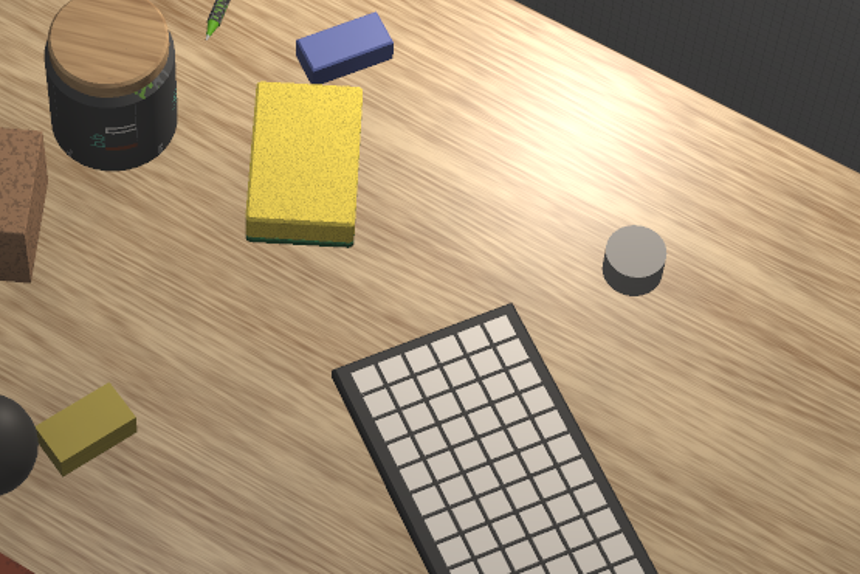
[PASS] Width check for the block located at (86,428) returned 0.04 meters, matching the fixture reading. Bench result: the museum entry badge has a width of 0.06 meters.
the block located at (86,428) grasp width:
0.04 meters
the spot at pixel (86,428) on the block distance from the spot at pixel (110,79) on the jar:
0.26 meters
